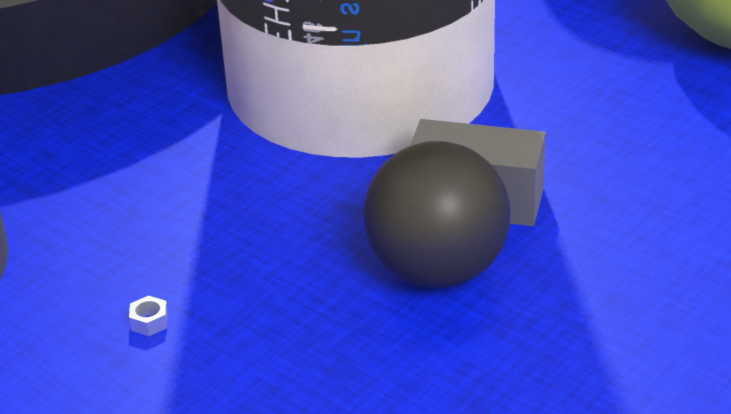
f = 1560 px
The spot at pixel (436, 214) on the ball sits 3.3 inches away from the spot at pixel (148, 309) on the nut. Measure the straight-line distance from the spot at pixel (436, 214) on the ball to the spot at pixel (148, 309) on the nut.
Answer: 3.3 inches.
